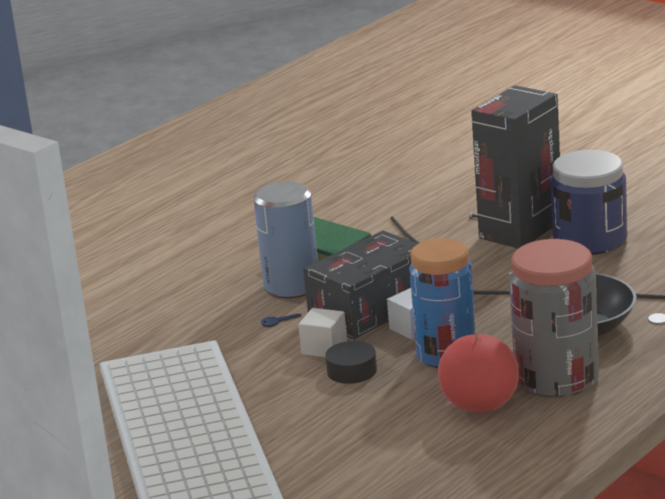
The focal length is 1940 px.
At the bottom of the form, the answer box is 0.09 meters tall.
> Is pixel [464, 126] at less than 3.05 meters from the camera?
yes
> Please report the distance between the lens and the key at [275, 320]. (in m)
Its depth is about 2.18 meters.
